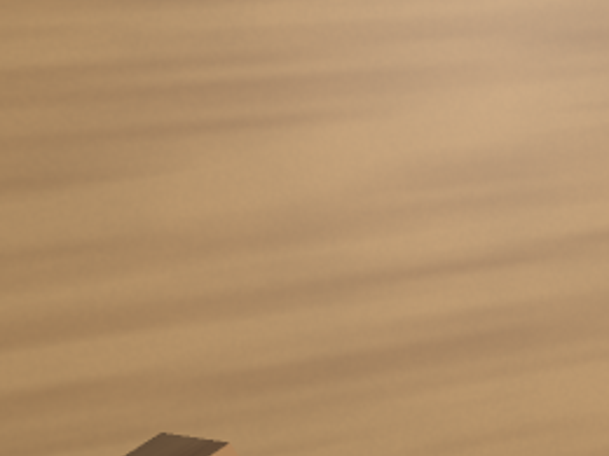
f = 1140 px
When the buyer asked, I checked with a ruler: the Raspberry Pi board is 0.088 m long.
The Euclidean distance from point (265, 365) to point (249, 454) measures 0.011 m.
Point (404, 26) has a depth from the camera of 0.157 m.
